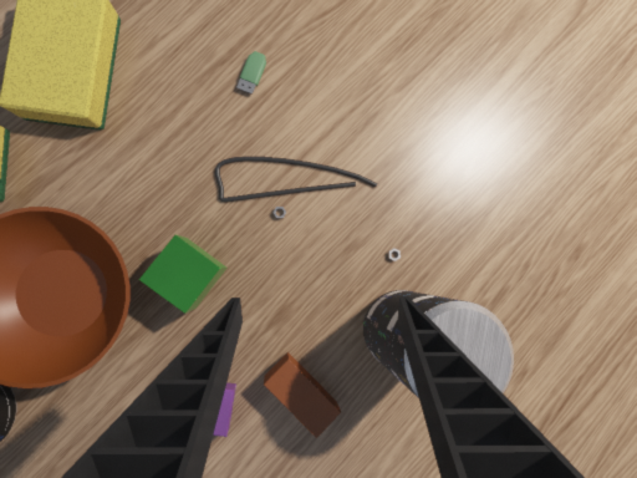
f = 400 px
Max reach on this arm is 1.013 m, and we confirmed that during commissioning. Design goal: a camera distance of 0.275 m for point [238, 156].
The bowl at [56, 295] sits 0.322 m from the camera.
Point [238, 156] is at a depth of 0.348 m.
